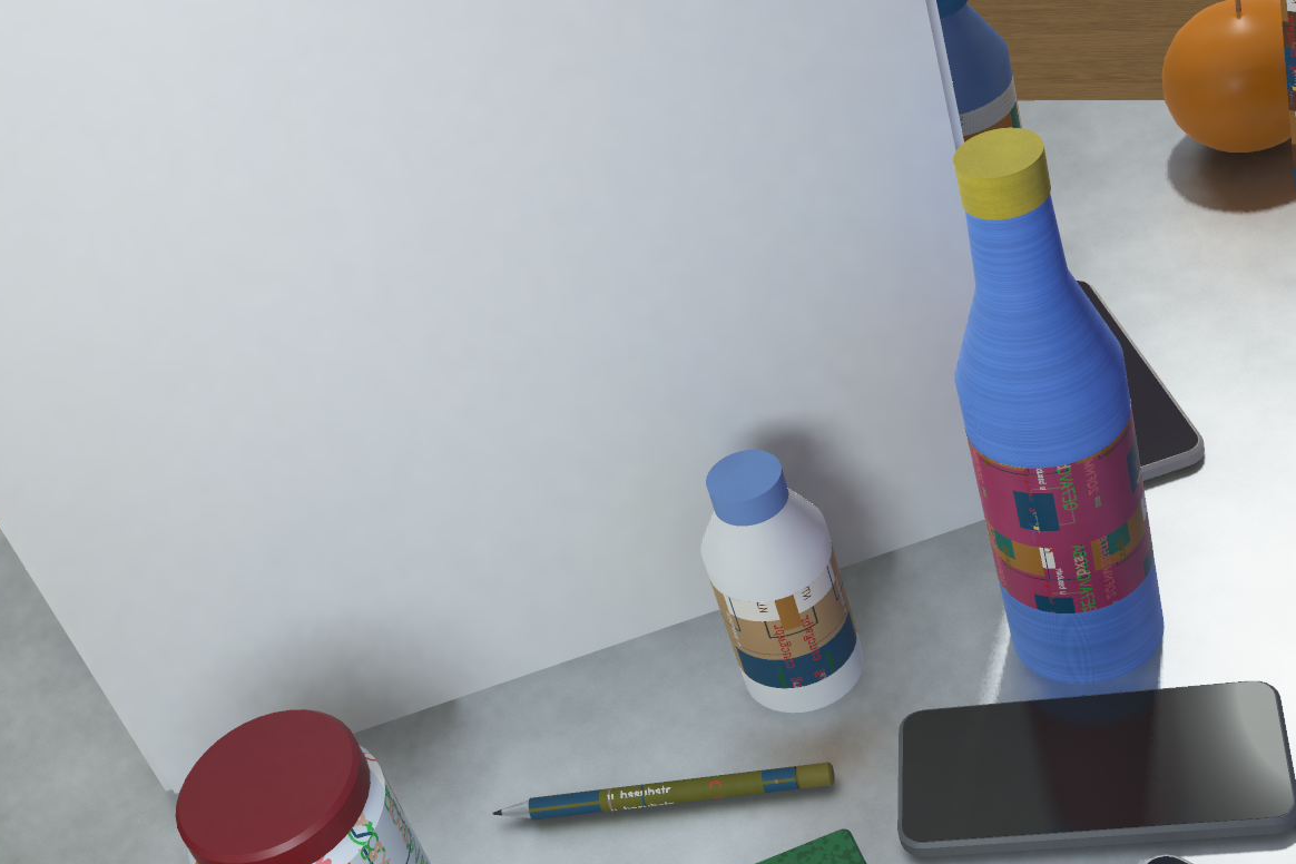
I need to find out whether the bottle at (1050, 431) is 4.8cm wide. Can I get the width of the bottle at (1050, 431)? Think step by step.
Depth ≈ 70.9 cm
Edge pixels: (963, 419), (1128, 393)
Apparent size = sqrt((1128 - 963)^2 + (419 - 393)^2) = 167 px
Focal length ≈ 1970 px
Real size = depth * apparent size / focal length = 70.9 * 167 / 1970 = 6.0 cm
